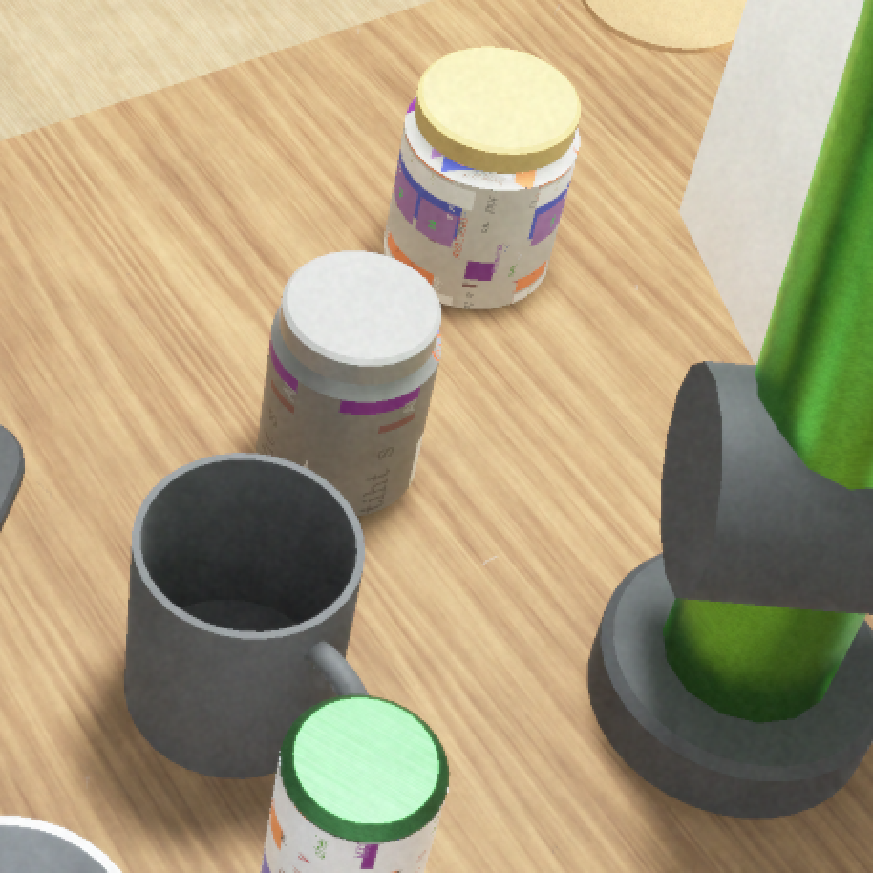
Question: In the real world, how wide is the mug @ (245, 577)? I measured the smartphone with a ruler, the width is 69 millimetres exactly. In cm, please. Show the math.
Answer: Depth ≈ 73.4 cm
Edge pixels: (128, 616), (352, 616)
Size in the image = 352 - 128 = 224 px
Focal length ≈ 2030 px
Physical size = depth * size in the image / focal length = 73.4 * 224 / 2030 = 8.1 cm
